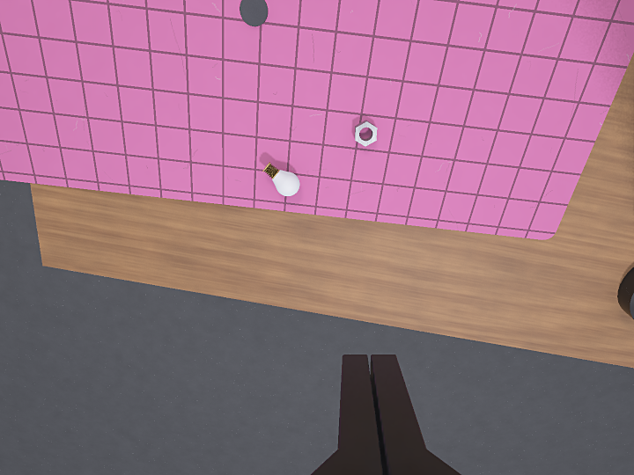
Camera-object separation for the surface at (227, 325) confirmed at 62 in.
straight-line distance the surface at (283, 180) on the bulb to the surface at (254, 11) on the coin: 5.5 in
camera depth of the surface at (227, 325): 62 in
